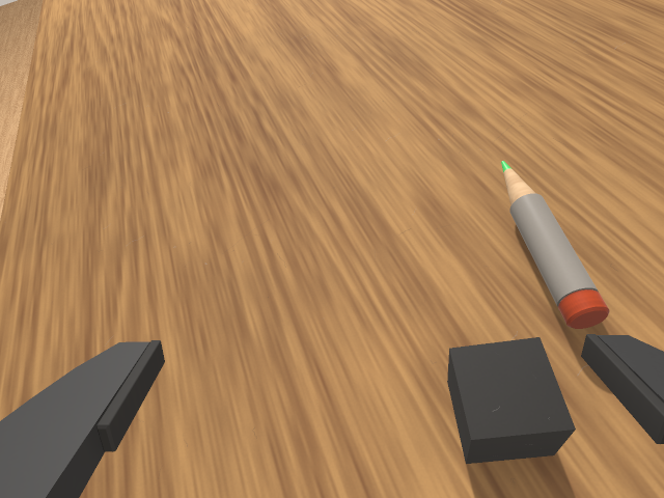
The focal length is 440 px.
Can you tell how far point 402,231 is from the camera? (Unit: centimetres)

20.7

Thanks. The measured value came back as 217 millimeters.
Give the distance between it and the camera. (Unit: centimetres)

21.7

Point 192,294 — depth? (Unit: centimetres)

21.6

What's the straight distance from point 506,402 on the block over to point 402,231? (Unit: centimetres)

10.3

